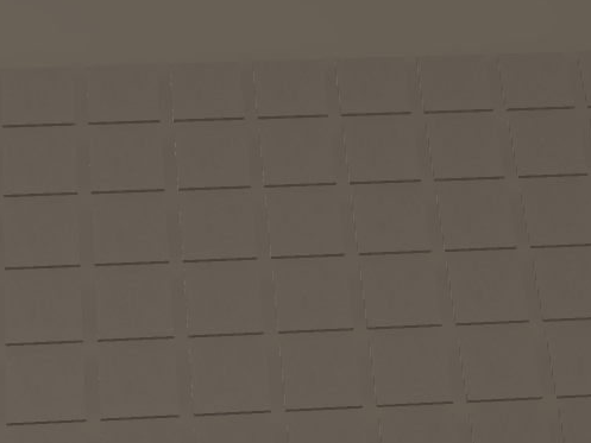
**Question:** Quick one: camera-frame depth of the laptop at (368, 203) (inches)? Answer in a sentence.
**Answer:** Relative to the camera, the laptop at (368, 203) sits at a depth of 20.1 in.

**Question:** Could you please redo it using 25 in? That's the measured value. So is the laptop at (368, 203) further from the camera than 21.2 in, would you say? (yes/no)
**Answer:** yes

